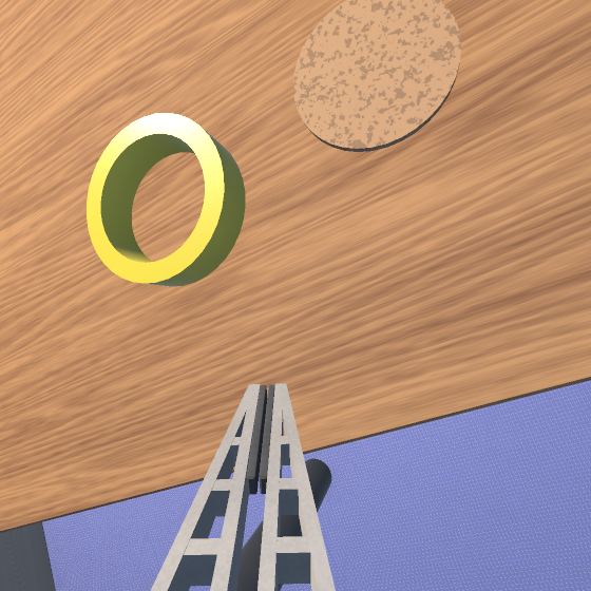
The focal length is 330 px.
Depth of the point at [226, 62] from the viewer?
20.9 cm

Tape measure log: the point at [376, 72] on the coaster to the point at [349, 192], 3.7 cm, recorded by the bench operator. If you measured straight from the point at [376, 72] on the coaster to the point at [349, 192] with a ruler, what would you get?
3.7 cm

